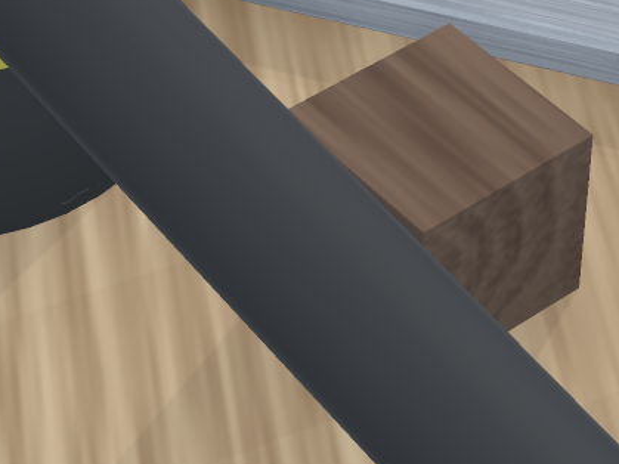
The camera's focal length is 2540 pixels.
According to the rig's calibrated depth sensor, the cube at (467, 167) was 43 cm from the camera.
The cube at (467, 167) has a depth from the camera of 43 cm.
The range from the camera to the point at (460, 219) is 42 cm.
